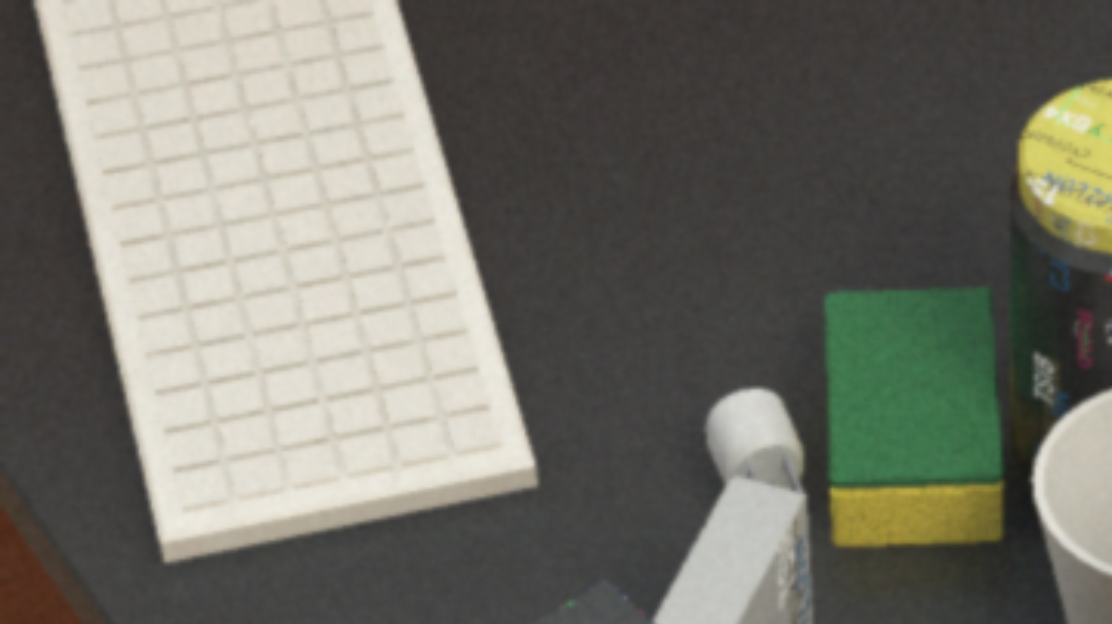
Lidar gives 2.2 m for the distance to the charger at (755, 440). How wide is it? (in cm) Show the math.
Depth = 220.0 cm (as stated)
Edges: (708, 441), (798, 441)
Size in pixels = 798 − 708 = 90 px
Focal length ≈ 5040 px
Physical size = depth × size in pixels ÷ focal length = 220.0 × 90 ÷ 5040 = 3.9 cm
